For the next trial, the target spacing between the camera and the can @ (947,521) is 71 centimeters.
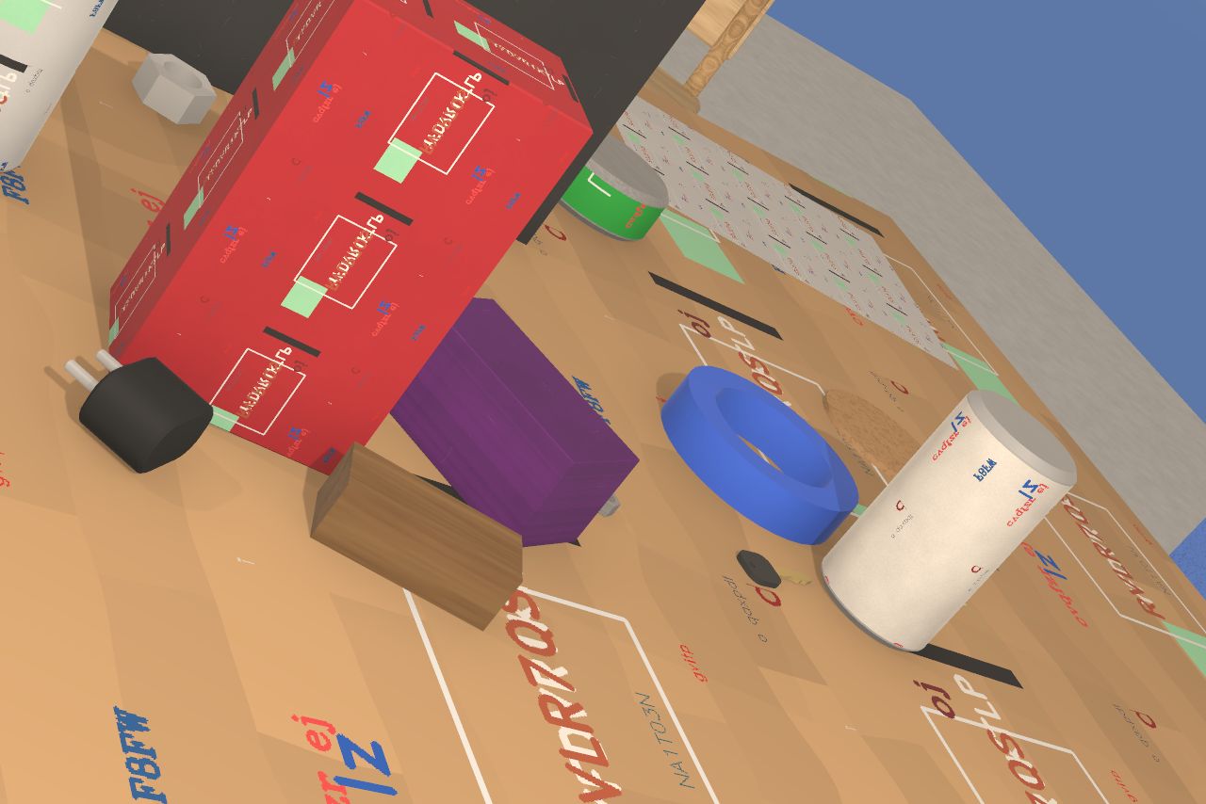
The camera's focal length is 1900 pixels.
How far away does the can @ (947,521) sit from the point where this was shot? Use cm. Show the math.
True size ≈ 13.1 cm
Endpoints: (855, 623), (1037, 421)
Size in pixels = √((1037 - 855)² + (623 - 421)²) = 272 px
Distance = focal length · true size / size in pixels = 1900 · 13.1 / 272 = 91.5 cm
